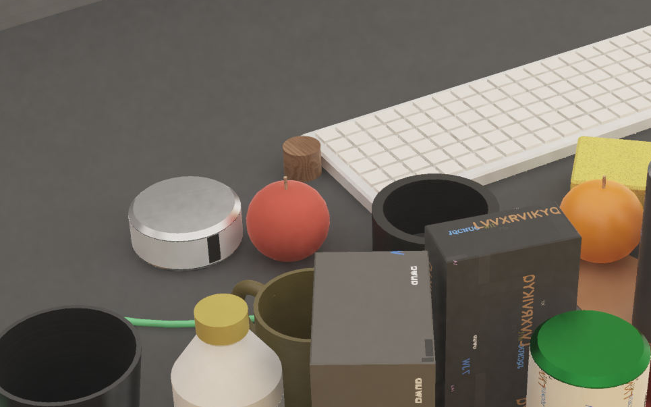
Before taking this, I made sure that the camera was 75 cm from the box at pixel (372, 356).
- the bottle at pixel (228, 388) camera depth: 79 cm
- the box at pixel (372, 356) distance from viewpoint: 75 cm
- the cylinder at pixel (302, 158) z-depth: 115 cm
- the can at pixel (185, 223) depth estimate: 106 cm
